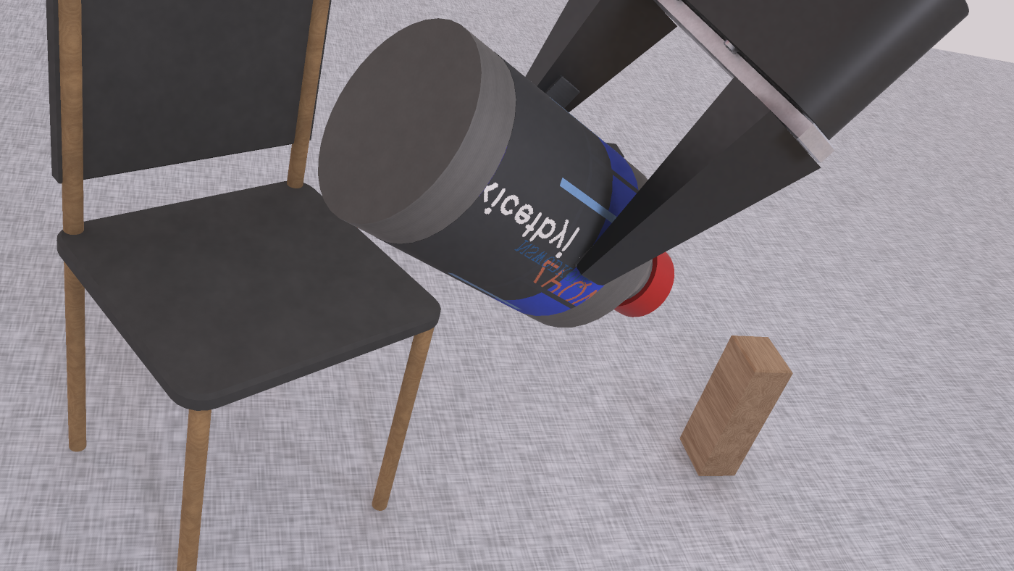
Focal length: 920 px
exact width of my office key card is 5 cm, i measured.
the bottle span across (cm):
6
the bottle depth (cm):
25
